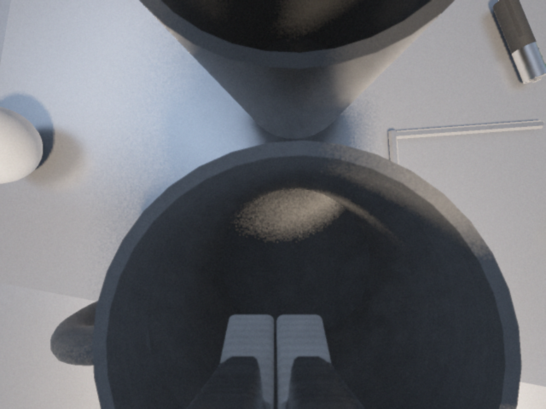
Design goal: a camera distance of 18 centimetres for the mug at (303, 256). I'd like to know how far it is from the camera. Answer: That's 16.9 centimetres.
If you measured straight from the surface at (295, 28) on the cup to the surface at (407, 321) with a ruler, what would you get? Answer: Looks like 14.7 centimetres.
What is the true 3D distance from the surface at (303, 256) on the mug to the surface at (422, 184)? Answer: Approximately 11.2 centimetres.
